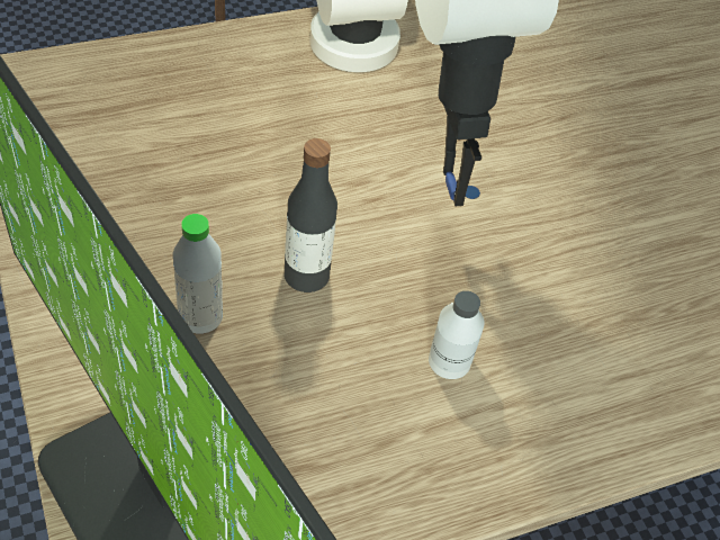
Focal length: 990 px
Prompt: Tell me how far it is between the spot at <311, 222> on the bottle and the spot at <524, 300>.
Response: About 31.9 centimetres

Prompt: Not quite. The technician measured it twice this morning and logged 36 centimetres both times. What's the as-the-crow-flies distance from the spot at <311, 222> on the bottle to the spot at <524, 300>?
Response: 36 centimetres

